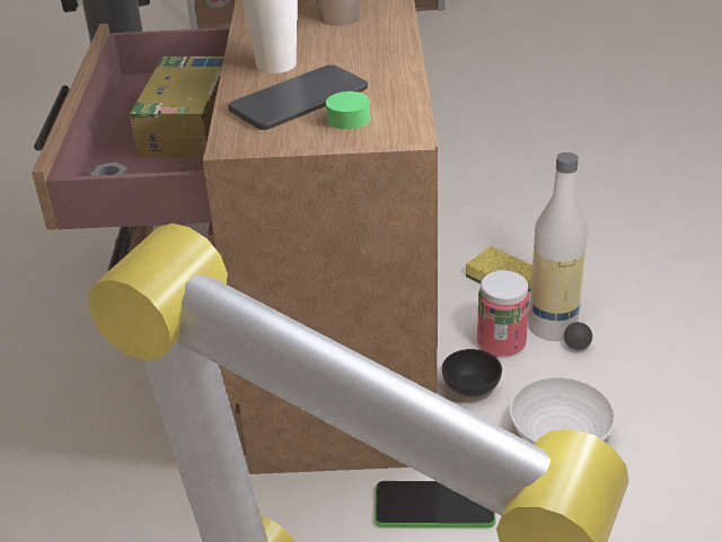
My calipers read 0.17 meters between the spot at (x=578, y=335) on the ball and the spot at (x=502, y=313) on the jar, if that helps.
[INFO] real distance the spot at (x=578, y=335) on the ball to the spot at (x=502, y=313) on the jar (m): 0.17
